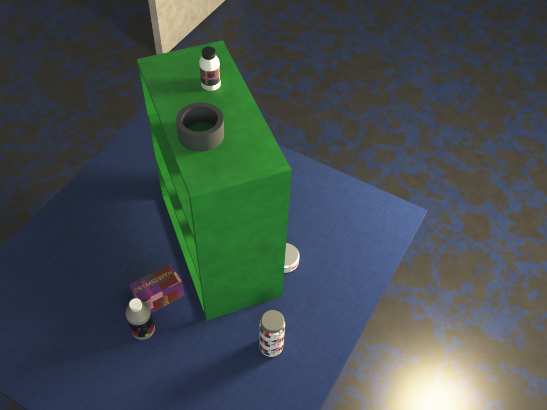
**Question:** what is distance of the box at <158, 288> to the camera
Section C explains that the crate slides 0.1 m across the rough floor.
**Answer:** 1.63 m

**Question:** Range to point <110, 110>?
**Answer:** 3.08 m

